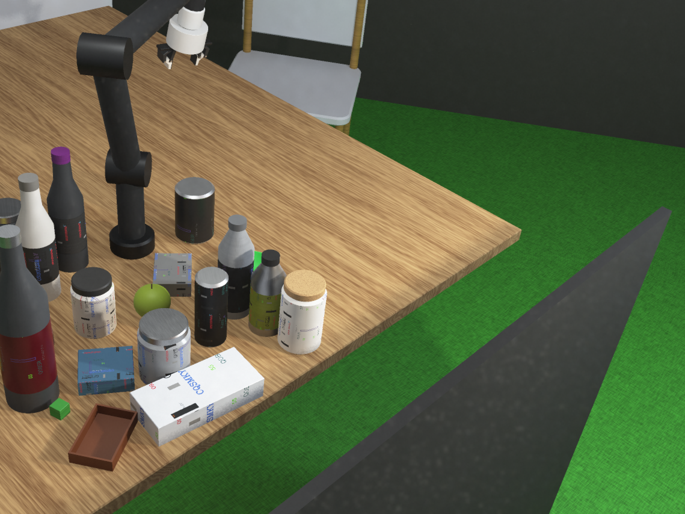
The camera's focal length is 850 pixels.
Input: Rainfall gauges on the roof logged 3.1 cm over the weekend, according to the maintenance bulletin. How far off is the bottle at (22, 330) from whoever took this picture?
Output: 115.4 cm
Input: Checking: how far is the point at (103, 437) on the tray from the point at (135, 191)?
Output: 46.6 cm
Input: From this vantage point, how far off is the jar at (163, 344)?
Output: 125.6 cm
